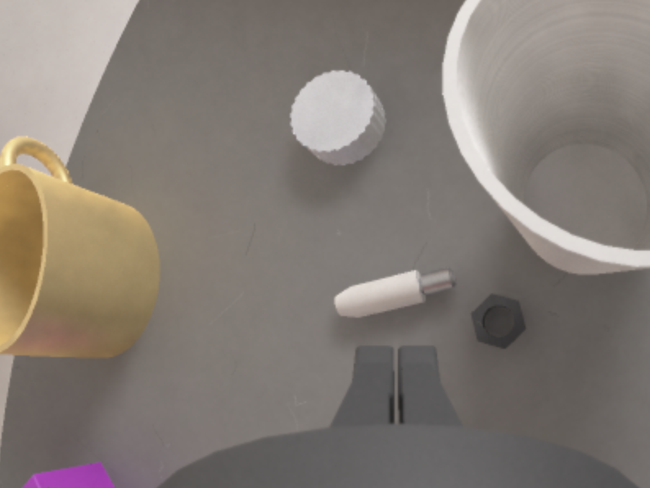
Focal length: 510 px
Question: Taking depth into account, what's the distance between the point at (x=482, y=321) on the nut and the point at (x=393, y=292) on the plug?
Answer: About 1.4 in.

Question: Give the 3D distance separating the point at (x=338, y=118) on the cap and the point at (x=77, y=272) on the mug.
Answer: About 5.2 in.

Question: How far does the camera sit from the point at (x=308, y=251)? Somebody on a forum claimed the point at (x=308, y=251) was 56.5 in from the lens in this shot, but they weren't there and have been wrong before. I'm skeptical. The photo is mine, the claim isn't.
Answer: About 9.1 in.

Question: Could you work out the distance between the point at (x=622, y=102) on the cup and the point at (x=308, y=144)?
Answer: About 5.1 in.

